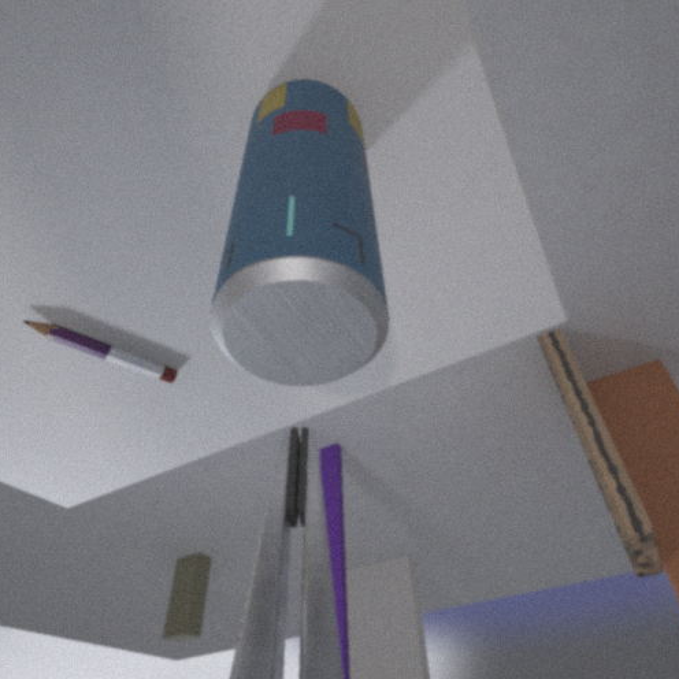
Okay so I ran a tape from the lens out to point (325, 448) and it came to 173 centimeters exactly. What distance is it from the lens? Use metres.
1.73 m.
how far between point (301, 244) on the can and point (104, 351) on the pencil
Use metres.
0.202 m.
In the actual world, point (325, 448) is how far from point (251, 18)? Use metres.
1.643 m.
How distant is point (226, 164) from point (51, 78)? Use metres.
0.064 m.
